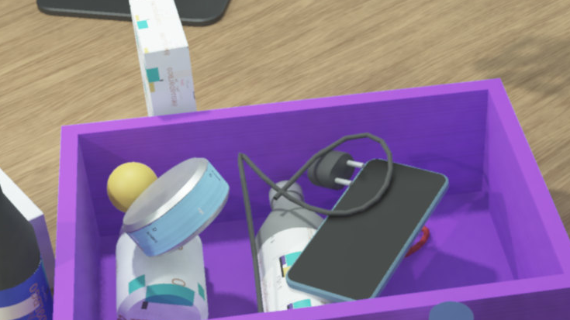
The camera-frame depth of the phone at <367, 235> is 96 cm.
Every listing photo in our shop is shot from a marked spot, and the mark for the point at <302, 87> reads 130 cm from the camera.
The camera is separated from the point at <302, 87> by 130 cm.
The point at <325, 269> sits 96 cm from the camera.
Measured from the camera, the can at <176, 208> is 94 cm away.
